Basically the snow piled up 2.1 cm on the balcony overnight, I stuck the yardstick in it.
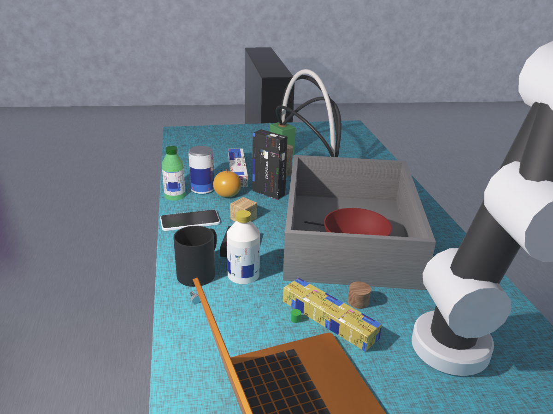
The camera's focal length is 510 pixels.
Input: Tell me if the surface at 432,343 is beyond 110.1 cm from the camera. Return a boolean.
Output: False
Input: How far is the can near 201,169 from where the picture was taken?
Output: 138.3 cm
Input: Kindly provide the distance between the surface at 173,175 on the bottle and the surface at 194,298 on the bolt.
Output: 44.9 cm
